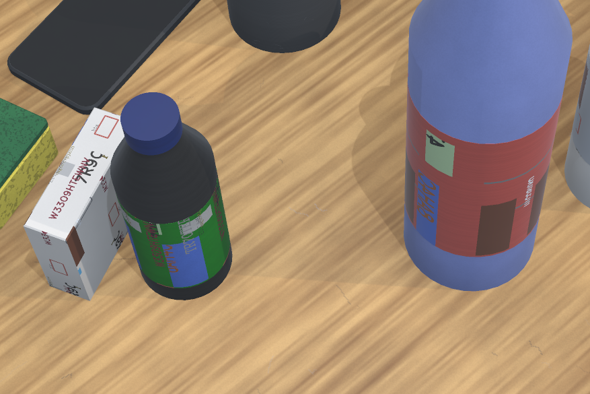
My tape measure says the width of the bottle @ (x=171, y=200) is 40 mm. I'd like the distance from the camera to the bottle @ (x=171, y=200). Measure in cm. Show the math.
Physical size: about 4.0 cm, as given
Opposite edges: (121, 210), (218, 181)
Size in the image = sqrt((218 - 121)^2 + (210 - 181)^2) = 101 px
Focal length: about 1310 px
Depth = focal length * physical size / size in the image = 1310 * 4.0 / 101 = 51.9 cm
